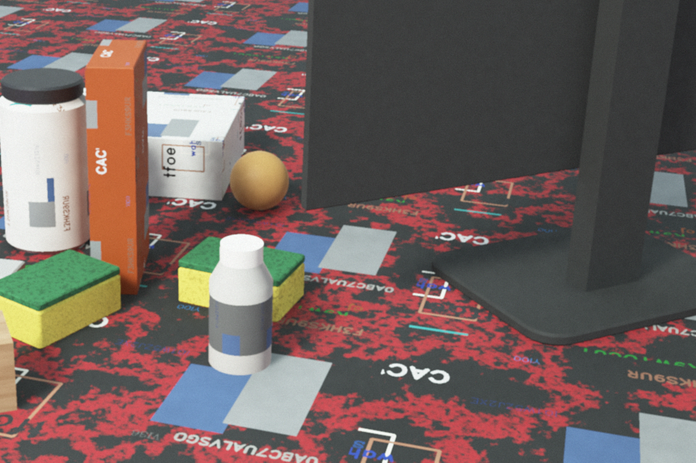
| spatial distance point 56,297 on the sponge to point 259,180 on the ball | 294 mm |
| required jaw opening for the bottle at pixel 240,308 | 44 mm |
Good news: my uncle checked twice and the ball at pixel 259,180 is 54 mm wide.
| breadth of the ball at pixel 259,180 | 54 mm |
